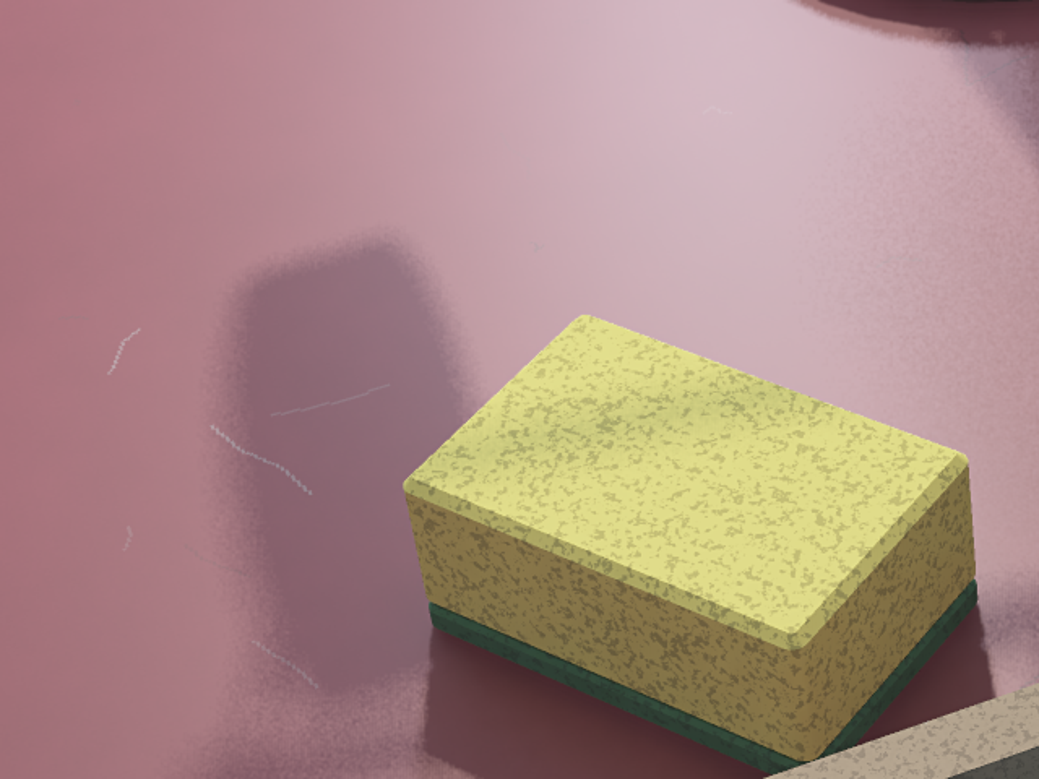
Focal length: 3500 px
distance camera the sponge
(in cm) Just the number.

62.2

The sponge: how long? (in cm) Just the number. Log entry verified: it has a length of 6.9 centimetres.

6.9

